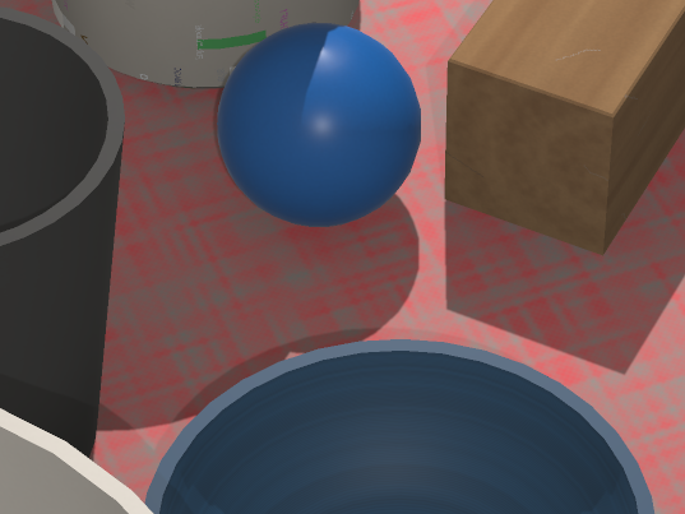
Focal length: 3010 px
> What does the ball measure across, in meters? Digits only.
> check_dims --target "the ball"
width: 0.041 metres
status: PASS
0.041
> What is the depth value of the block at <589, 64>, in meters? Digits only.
0.606
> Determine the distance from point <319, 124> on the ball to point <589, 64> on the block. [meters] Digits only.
0.056
